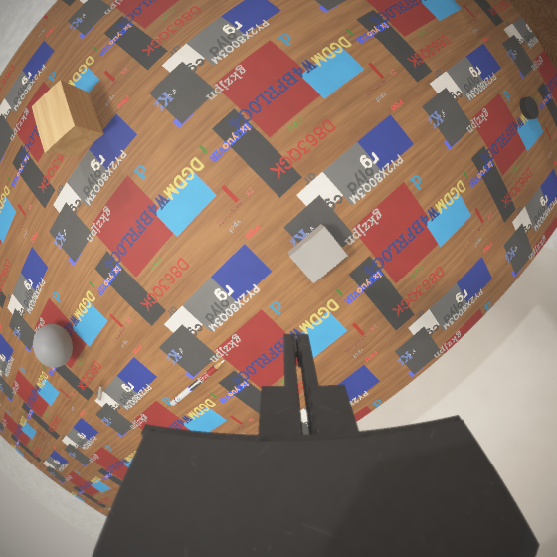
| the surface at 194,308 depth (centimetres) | 29.7 |
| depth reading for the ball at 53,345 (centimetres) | 26 |
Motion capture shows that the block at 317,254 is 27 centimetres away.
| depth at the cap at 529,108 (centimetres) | 22.7 |
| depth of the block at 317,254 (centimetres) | 27 |
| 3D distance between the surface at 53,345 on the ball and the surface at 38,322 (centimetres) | 8.7 |
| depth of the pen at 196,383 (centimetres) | 33.2 |
